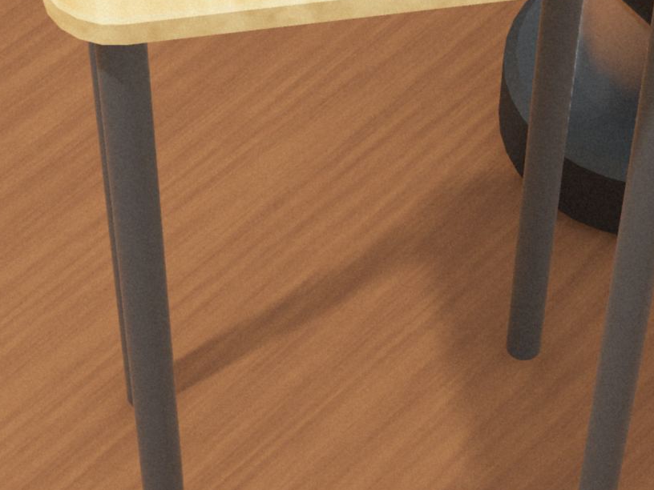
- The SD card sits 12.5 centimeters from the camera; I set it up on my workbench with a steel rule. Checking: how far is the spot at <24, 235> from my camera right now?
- approx. 78.4 centimeters
